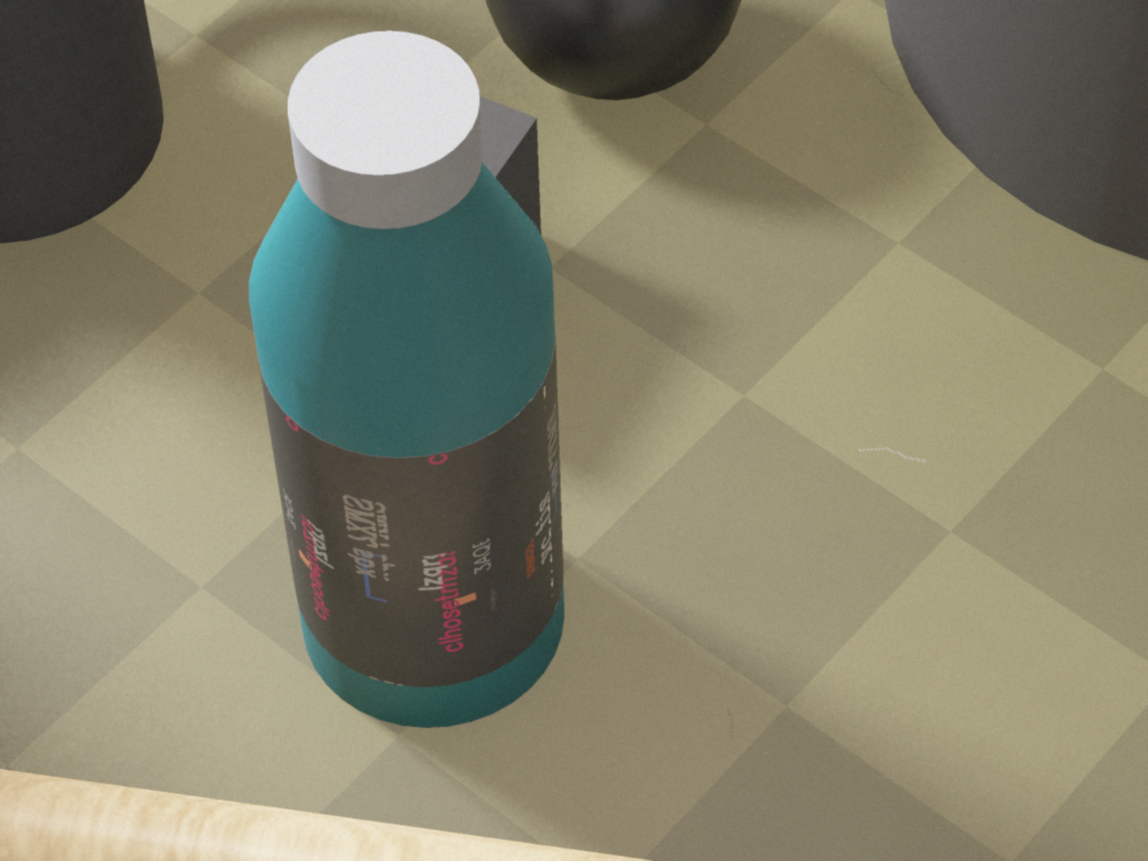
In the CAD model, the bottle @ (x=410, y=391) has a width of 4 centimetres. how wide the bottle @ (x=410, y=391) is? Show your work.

Real size = 4.0 cm (given)
Answer: 4.0 cm
